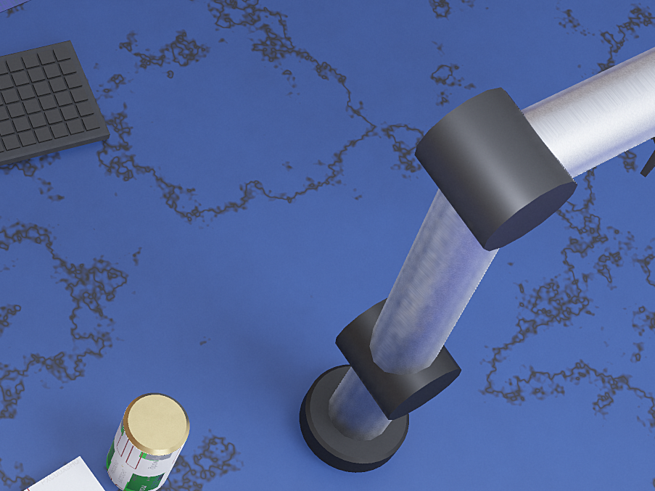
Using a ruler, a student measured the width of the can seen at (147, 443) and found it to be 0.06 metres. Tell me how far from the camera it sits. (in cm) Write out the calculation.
Actual span = 6.0 cm (from the question)
Edge pixels: (118, 429), (176, 458)
Span in the image = √((176 - 118)² + (458 - 429)²) = 65 px
Focal length ≈ 1840 px
Depth = focal length · actual span / span in the image = 1840 · 6.0 / 65 = 169.8 cm
